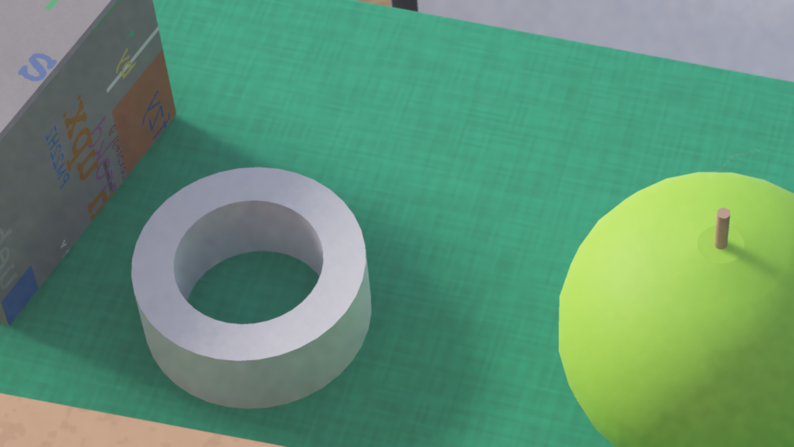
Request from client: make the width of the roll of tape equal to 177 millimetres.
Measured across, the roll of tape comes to 49 millimetres.
